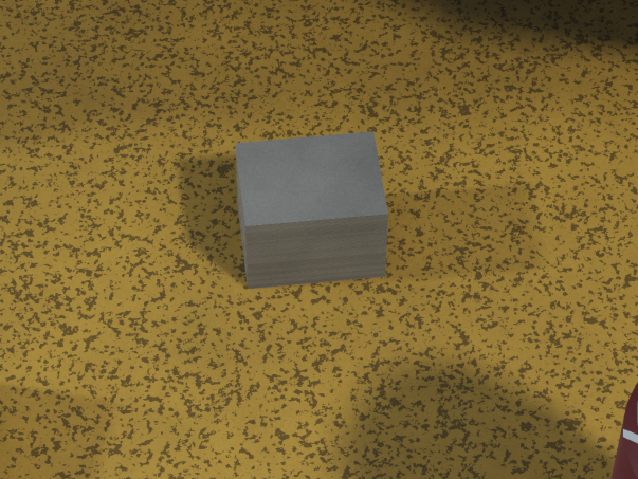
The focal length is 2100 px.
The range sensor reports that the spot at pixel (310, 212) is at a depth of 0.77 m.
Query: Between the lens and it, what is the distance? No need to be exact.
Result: 0.77 m
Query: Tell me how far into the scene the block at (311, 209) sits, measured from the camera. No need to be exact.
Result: 0.77 m
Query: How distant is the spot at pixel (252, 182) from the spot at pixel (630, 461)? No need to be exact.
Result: 0.22 m
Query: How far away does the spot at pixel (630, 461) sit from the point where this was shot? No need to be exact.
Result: 0.61 m
